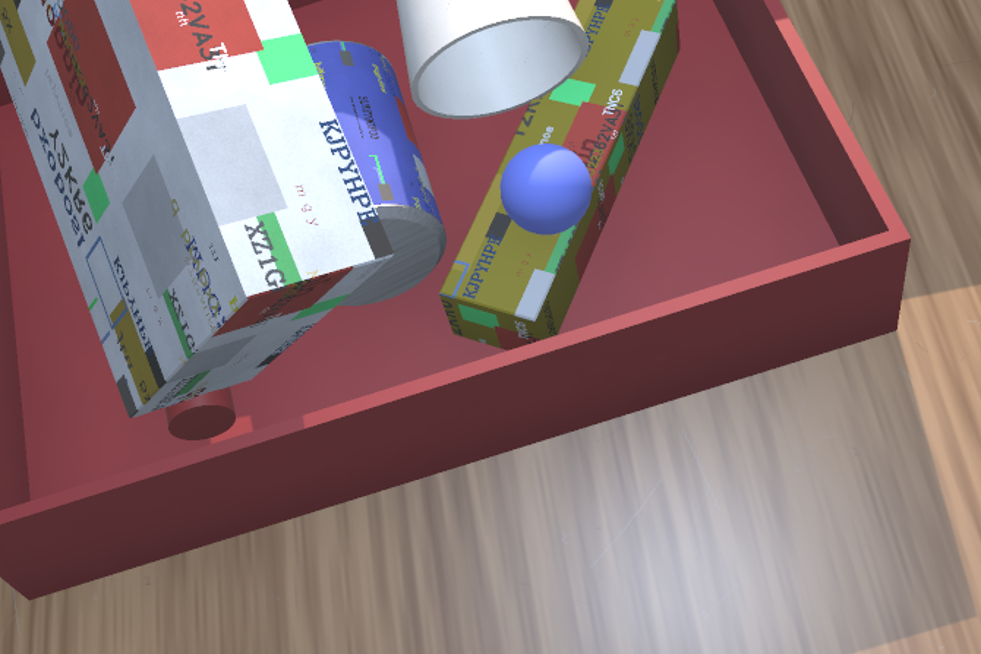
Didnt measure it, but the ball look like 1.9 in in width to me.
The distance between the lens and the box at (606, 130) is 26.3 in.
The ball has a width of 1.5 in.
